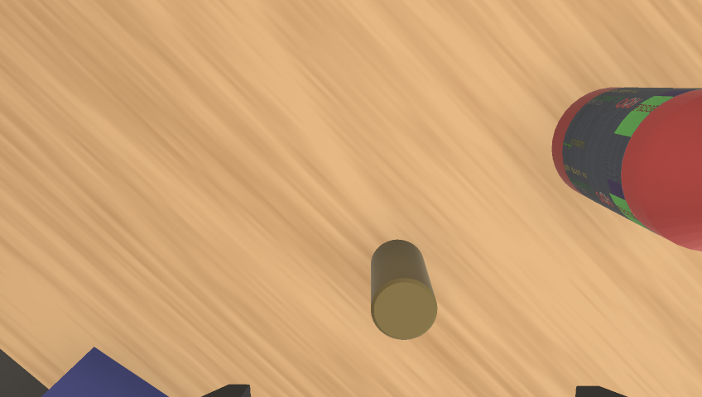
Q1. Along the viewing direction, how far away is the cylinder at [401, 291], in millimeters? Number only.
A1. 218

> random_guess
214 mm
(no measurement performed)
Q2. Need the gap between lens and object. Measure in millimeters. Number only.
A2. 218

